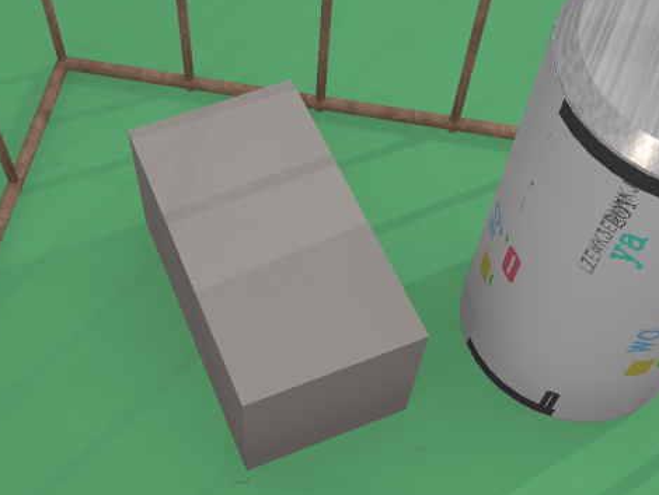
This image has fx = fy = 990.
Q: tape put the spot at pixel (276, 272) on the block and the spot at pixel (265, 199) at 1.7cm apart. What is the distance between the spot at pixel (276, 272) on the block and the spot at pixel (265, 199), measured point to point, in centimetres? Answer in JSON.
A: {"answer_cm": 1.7}
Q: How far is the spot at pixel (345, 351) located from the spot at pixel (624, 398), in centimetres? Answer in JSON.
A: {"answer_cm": 6.1}
